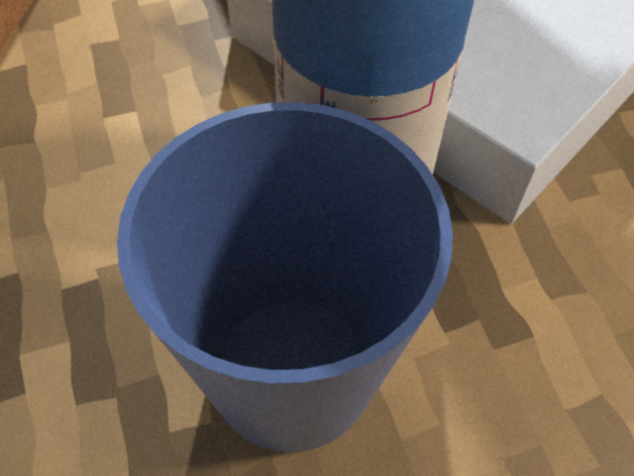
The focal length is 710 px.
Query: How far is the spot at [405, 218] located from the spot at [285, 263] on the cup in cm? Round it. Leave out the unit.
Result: 6
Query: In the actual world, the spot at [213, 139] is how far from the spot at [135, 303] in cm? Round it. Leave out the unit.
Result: 6
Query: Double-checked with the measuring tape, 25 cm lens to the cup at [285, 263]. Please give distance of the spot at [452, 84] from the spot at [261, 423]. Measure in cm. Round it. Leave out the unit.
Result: 12
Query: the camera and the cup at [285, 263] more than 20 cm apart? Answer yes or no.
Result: Yes.
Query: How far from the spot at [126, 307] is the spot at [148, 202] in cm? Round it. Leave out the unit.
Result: 10
